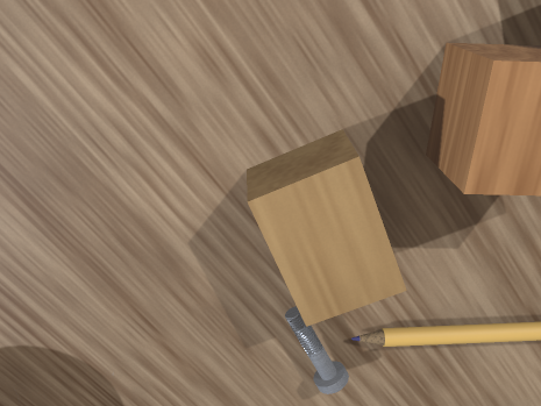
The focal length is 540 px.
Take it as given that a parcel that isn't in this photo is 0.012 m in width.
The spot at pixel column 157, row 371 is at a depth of 0.244 m.
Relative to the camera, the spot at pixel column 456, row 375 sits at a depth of 0.252 m.
